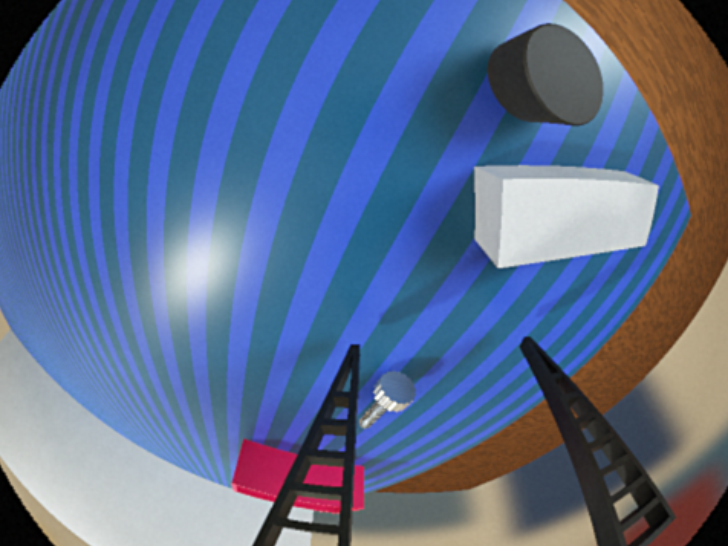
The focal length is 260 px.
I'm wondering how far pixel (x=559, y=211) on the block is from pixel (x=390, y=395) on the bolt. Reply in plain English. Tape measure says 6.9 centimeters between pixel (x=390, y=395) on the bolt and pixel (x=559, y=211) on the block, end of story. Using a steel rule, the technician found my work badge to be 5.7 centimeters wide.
I get 6.9 centimeters.
